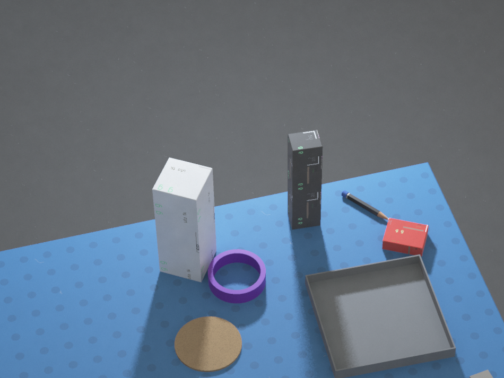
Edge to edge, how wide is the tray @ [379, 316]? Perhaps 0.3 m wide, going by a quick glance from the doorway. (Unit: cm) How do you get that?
Distance from the camera ≈ 246.3 cm
Opposite edges: (319, 327), (438, 304)
Span in pixels = √((438 − 319)² + (327 − 304)²) = 121 px
Focal length ≈ 1580 px
Physical span = distance from the camera × span in pixels / focal length = 246.3 × 121 / 1580 = 18.9 cm
